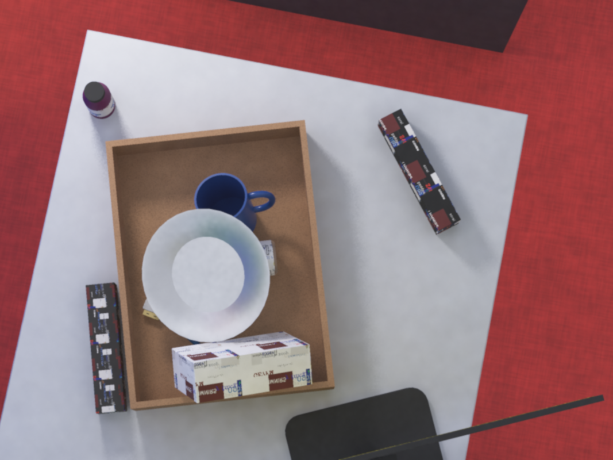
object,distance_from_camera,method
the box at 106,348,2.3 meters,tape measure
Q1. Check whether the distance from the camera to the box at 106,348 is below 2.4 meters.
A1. Yes

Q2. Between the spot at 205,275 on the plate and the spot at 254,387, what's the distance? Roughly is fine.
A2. 0.2 meters

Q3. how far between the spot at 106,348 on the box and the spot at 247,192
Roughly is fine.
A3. Straight line: 0.3 meters.

